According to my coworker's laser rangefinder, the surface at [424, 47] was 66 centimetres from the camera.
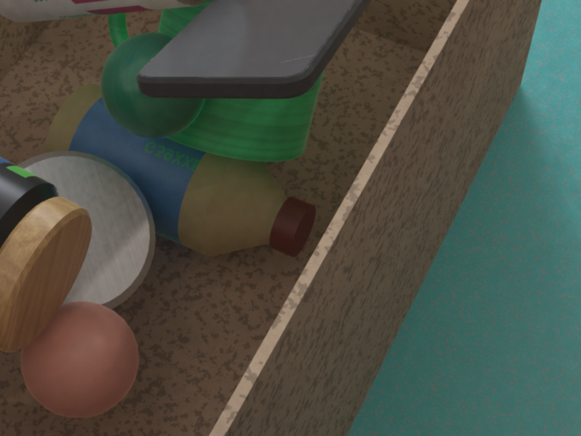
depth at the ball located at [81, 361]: 45.5 centimetres.
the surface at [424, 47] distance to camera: 66 centimetres.
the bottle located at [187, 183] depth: 53.8 centimetres.
